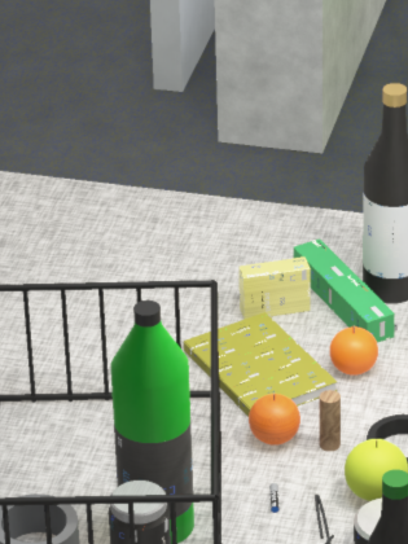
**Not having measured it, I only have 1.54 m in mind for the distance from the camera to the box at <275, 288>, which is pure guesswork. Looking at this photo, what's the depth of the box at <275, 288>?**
about 3.5 m

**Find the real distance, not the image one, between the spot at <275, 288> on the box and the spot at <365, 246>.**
about 0.13 m

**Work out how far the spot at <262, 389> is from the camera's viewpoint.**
about 3.37 m

